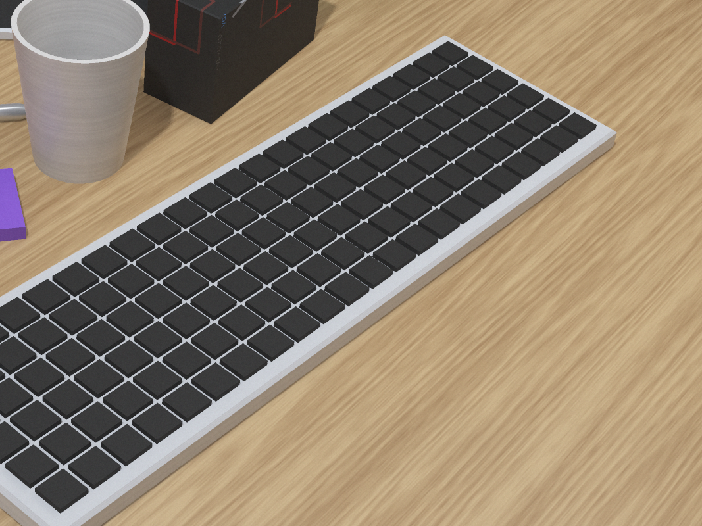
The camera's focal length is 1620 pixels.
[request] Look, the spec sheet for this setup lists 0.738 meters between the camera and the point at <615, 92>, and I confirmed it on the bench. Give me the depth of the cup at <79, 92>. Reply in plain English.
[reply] The cup at <79, 92> sits 0.606 meters from the camera.
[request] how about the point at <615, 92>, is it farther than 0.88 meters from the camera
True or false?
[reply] False
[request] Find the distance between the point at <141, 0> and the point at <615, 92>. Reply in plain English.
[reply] The Euclidean distance from the point at <141, 0> to the point at <615, 92> measures 0.22 meters.
